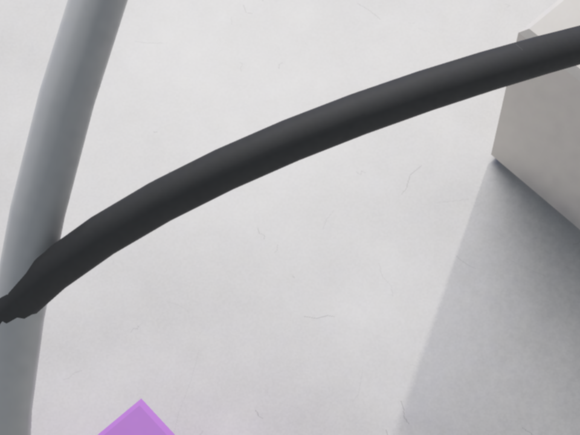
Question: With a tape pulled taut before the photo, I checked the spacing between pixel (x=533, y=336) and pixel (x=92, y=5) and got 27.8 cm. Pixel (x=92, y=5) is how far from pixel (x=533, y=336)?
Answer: 27.8 cm

